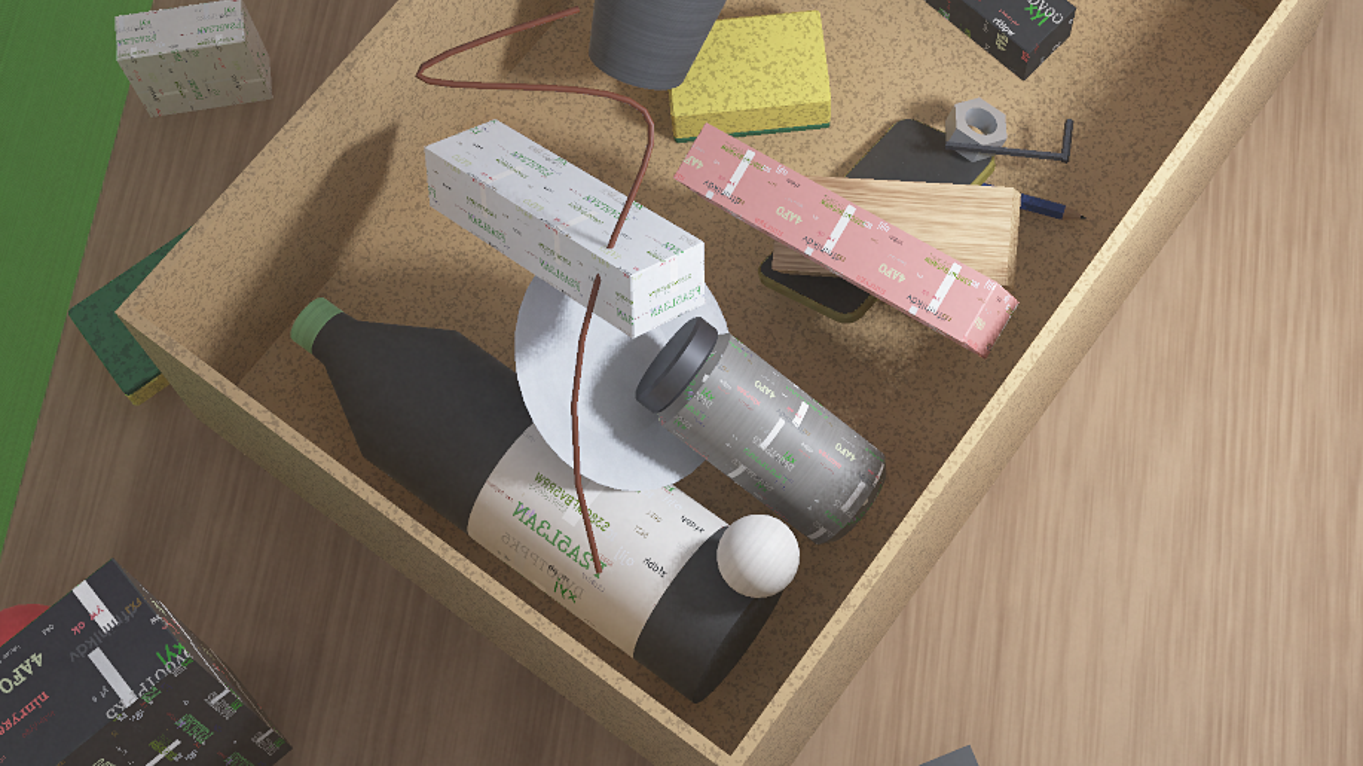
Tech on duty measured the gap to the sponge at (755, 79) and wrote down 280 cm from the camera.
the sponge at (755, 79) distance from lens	280 cm
